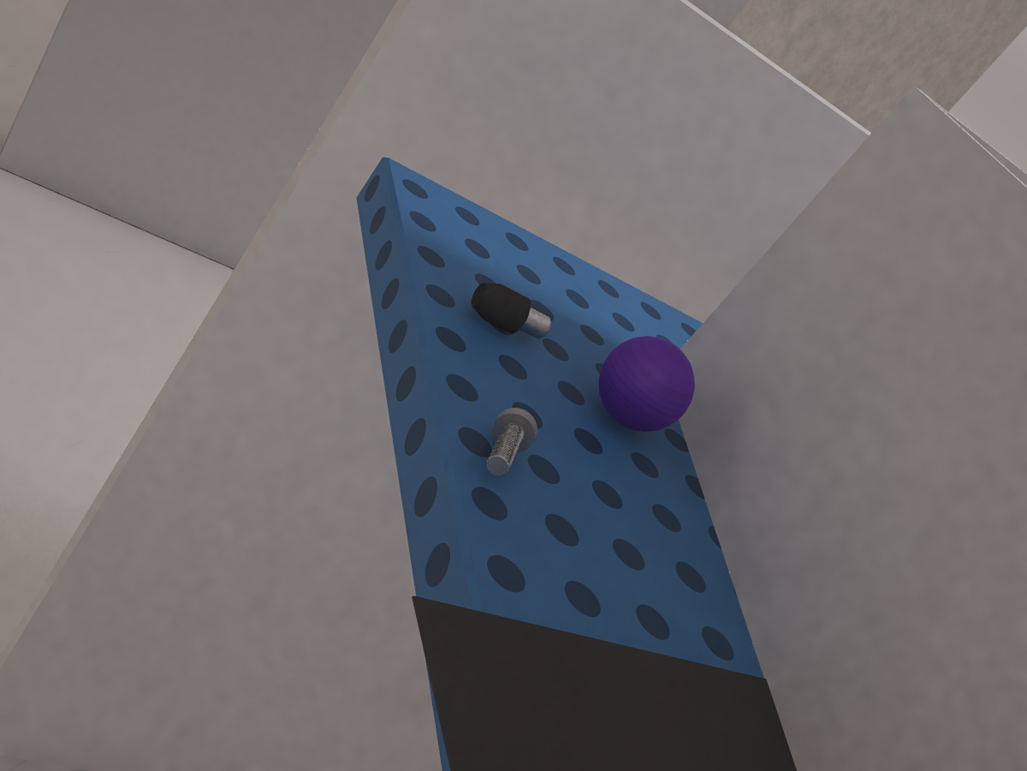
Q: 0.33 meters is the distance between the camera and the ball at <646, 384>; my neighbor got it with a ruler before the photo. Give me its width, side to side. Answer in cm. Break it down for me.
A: Distance from the camera ≈ 33.0 cm (from the question)
Edges: (612, 417), (680, 349)
Apparent size = sqrt((680 - 612)^2 + (417 - 349)^2) = 96 px
Focal length ≈ 1080 px
Actual size = distance from the camera * apparent size / focal length = 33.0 * 96 / 1080 = 2.9 cm
